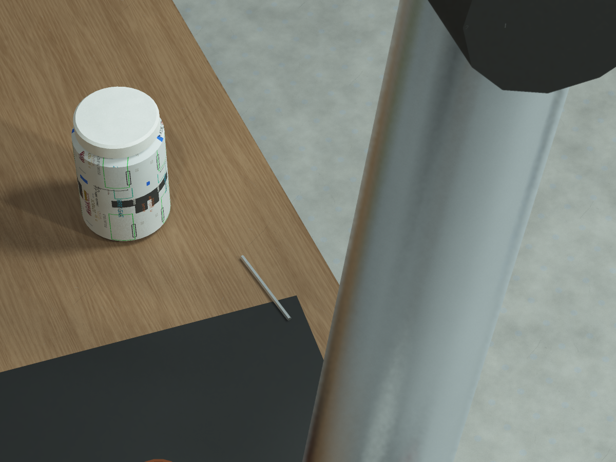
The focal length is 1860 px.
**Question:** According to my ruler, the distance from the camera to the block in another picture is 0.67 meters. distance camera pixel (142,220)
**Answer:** Pixel (142,220) sits about 1.5 meters away.

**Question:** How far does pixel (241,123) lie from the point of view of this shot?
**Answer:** 1.61 meters from the camera.

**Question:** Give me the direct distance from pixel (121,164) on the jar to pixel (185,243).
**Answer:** It's about 0.11 meters.

